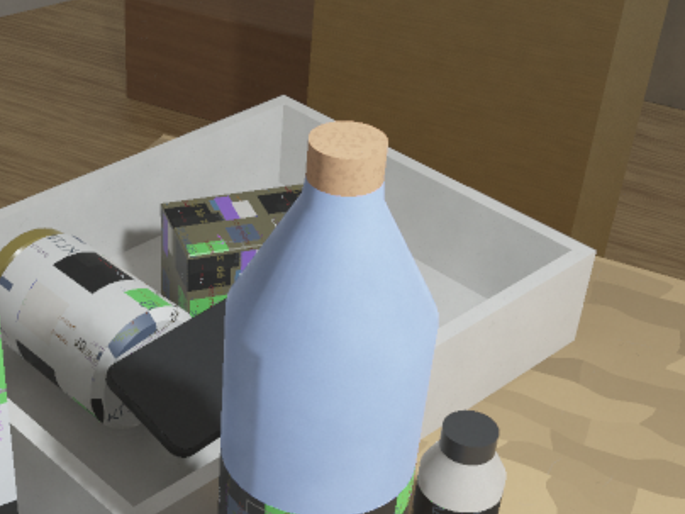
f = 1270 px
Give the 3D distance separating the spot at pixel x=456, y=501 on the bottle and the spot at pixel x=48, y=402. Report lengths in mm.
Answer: approx 286 mm
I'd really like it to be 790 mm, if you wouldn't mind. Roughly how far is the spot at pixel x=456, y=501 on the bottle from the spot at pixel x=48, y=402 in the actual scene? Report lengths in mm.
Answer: I get 286 mm.
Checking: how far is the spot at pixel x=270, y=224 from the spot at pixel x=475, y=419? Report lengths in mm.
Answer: I get 241 mm.
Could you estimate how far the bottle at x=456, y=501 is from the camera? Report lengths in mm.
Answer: Somewhere near 681 mm.
